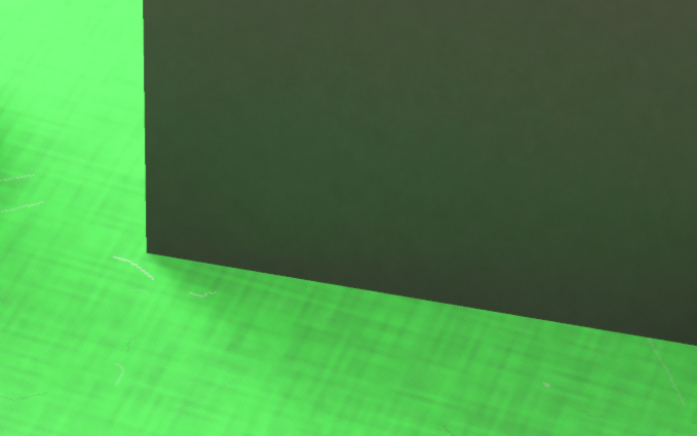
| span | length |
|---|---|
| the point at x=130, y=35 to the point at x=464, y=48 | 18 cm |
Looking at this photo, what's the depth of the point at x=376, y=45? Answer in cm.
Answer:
80.1
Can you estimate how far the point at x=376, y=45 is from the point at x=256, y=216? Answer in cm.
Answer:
7.7
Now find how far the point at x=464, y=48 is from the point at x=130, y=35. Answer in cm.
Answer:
18
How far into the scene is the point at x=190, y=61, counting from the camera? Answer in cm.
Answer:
81.8
